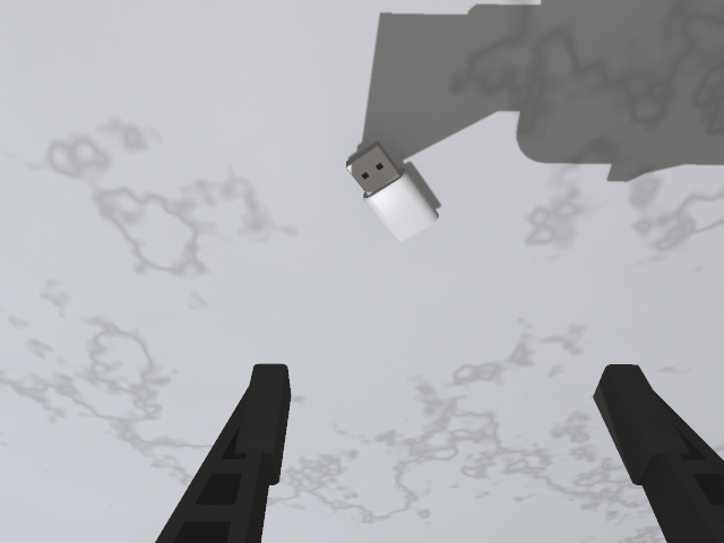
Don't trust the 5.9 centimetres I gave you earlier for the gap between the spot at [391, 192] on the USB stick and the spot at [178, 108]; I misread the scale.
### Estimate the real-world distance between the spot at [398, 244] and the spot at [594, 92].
~7.5 centimetres

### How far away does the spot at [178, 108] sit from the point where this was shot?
The camera is 14.9 centimetres from the spot at [178, 108].

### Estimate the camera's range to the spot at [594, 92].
It's about 14.5 centimetres away.

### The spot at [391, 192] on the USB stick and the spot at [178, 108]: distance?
Somewhere around 6.8 centimetres.

